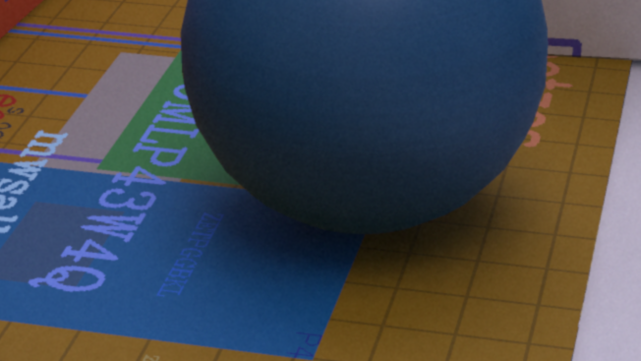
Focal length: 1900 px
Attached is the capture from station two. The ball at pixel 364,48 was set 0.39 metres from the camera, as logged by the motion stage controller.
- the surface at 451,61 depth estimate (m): 0.394
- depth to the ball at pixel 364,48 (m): 0.39
